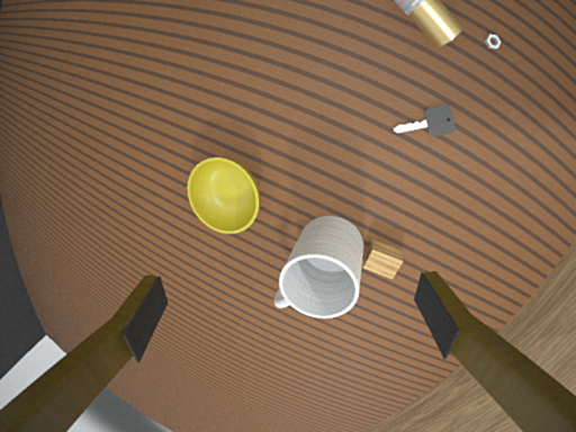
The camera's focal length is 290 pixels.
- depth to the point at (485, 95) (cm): 21.3
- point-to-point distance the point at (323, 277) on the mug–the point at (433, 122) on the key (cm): 20.6
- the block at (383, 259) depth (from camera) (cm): 29
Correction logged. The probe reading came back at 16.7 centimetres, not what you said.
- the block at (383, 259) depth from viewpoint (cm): 16.7
